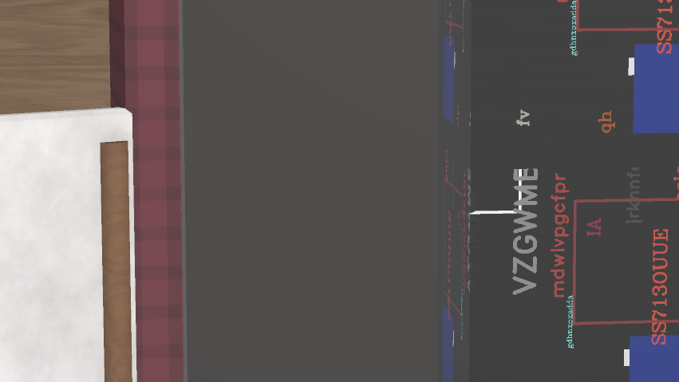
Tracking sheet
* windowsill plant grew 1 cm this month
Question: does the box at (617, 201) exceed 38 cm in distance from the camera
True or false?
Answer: true

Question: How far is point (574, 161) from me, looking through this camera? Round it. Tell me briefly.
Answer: Point (574, 161) is at a depth of 51 cm.

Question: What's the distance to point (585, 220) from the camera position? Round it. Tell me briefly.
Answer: The distance from the camera to point (585, 220) is 51 cm.

